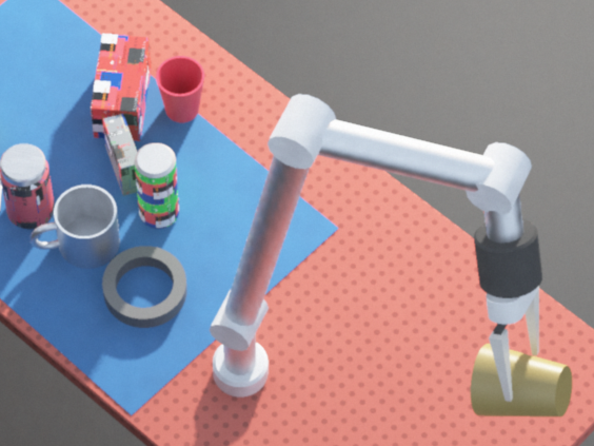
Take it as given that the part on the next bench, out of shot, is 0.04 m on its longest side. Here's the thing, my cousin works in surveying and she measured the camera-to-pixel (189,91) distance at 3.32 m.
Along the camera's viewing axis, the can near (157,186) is 3.13 m out.
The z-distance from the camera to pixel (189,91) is 3.32 m.
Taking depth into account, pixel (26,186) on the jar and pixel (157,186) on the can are 0.17 m apart.
